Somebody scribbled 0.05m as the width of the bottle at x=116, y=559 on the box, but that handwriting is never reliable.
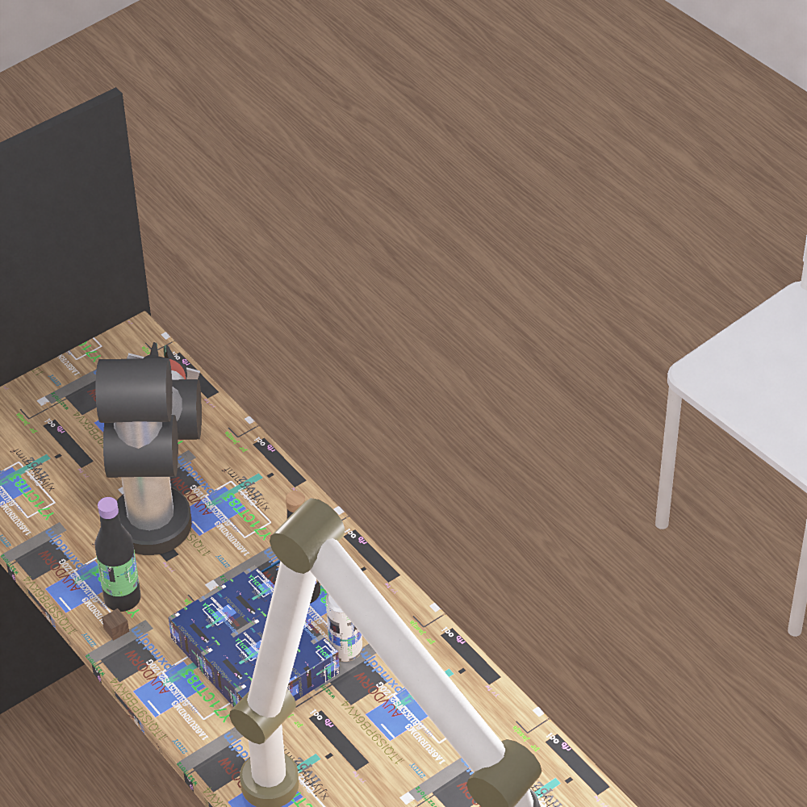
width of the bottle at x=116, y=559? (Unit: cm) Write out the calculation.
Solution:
Depth ≈ 375.8 cm
Edge pixels: (97, 557), (134, 551)
Size in the image = √((134 - 97)² + (557 - 551)²) = 37 px
Focal length ≈ 2390 px
Physical size = depth × size in the image / focal length = 375.8 × 37 / 2390 = 5.8 cm
